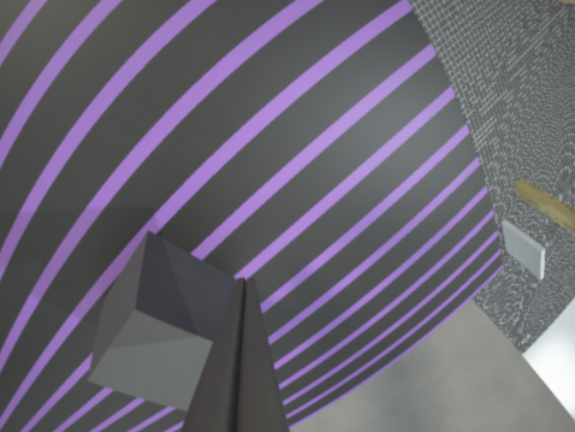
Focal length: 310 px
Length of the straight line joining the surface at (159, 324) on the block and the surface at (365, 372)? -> Approximately 0.213 metres.
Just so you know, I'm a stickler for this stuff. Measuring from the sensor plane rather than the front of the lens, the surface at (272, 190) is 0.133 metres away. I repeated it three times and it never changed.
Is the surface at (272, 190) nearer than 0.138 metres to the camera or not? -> Yes
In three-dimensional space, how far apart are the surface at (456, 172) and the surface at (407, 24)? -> It comes to 0.086 metres.
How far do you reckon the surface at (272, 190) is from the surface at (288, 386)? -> Straight line: 0.159 metres.
